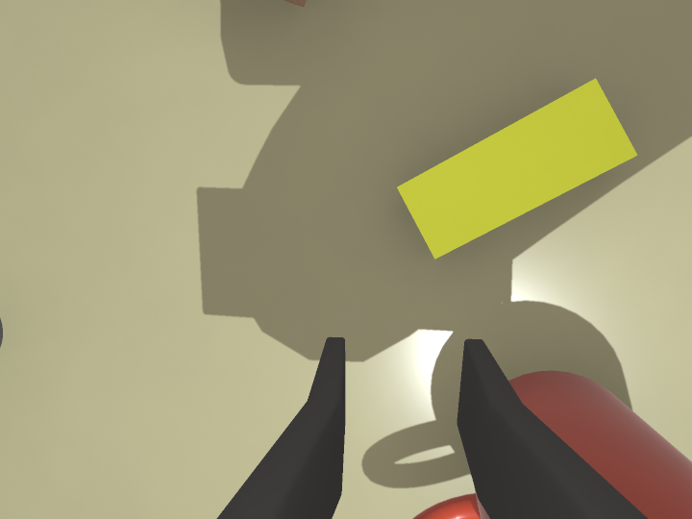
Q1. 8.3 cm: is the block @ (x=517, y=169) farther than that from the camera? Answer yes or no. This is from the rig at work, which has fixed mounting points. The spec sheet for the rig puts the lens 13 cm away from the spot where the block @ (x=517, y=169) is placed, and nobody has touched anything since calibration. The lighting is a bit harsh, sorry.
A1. yes

